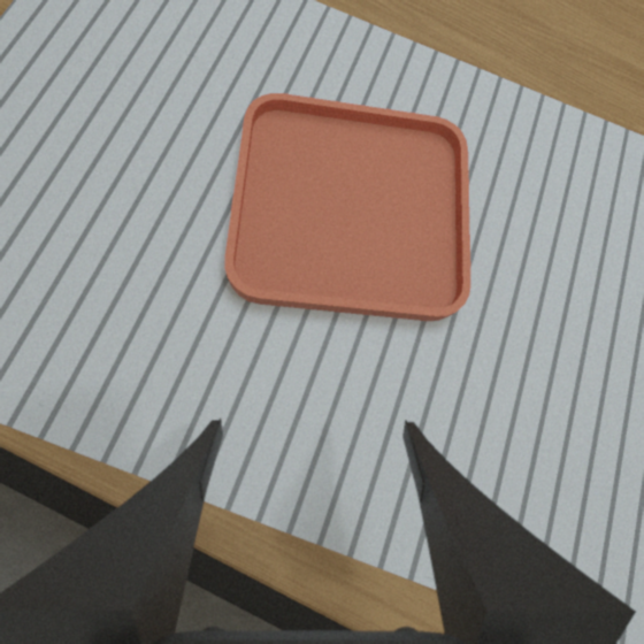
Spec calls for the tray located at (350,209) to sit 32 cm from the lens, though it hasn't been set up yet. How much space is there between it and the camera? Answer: about 25 cm
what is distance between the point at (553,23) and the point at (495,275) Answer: about 21.6 cm
